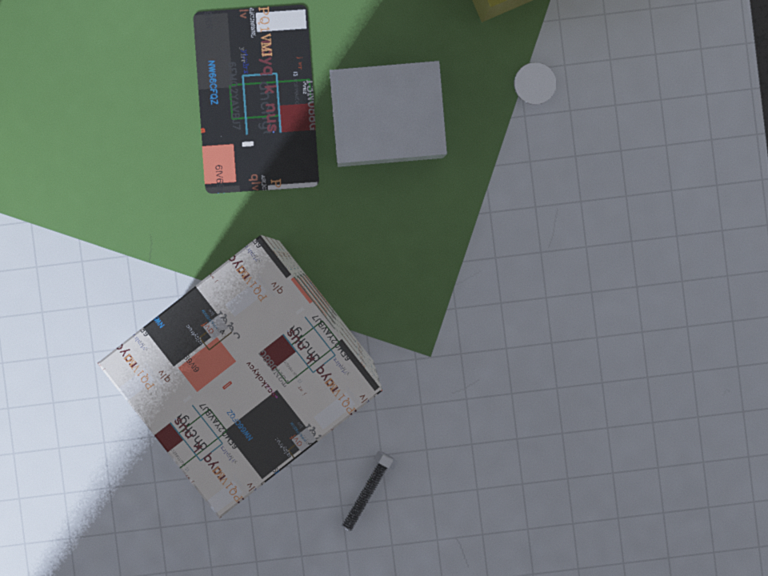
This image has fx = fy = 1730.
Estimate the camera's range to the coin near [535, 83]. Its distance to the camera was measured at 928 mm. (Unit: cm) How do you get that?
Depth = 92.8 cm (your figure)
So the depth is 92.8 cm.
